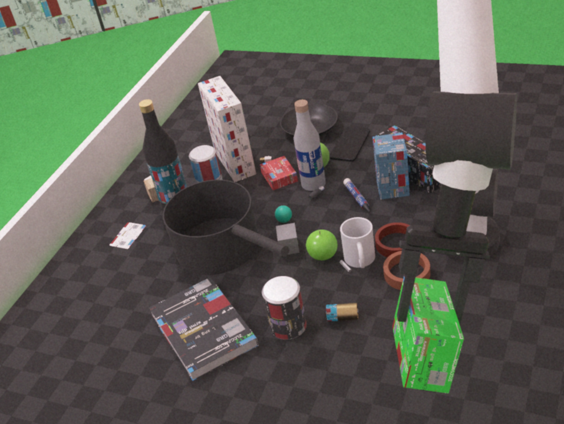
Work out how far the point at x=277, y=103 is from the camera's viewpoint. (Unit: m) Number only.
2.24
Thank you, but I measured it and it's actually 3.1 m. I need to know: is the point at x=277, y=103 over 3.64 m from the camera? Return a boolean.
False
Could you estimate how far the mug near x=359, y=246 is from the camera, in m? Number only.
2.23
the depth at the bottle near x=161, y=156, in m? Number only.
2.48
